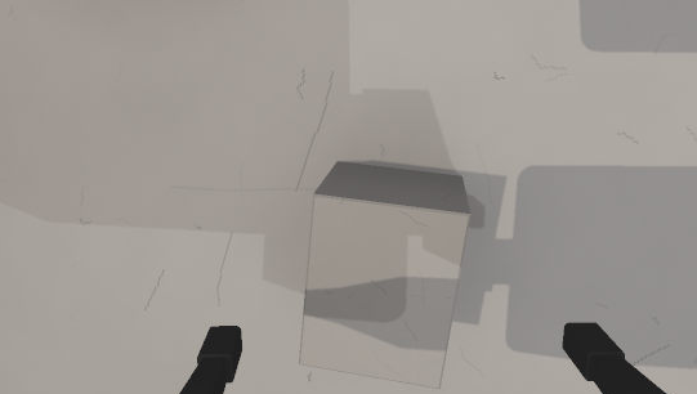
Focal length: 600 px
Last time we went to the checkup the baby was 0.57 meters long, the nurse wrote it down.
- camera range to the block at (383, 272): 0.16 meters
